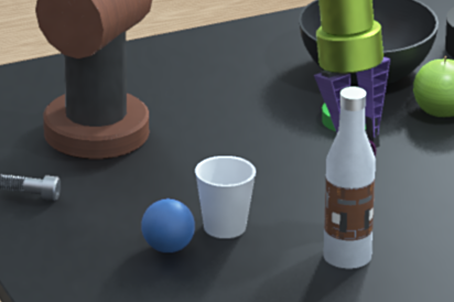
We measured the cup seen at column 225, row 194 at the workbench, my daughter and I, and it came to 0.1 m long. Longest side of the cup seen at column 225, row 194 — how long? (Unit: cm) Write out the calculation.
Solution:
Real span: about 10.0 cm, as given
There's nothing to calculate: the length is 10.0 cm.
